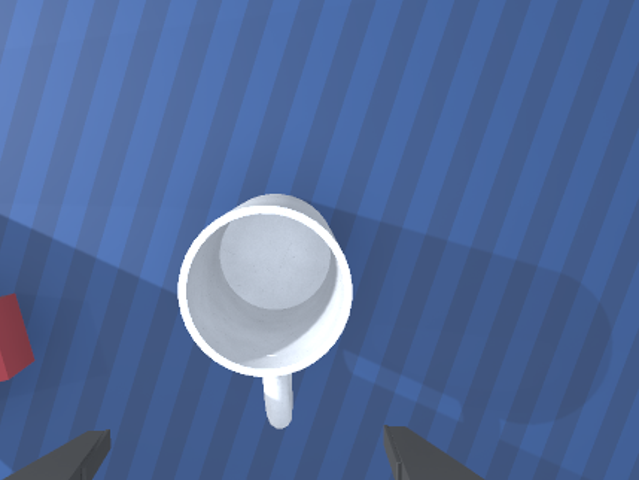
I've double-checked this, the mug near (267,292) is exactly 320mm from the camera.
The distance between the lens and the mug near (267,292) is 320mm.
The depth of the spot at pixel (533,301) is 330mm.
